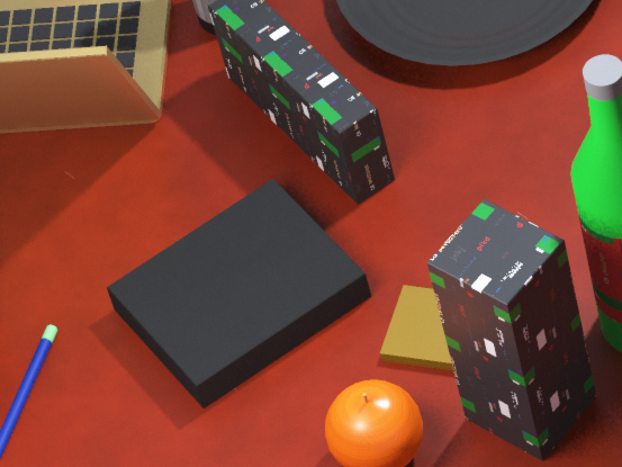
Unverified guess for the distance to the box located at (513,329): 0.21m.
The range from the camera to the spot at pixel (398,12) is 3.45m.
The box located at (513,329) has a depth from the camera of 3.02m.
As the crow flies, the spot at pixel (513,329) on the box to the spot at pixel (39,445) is 0.44m.
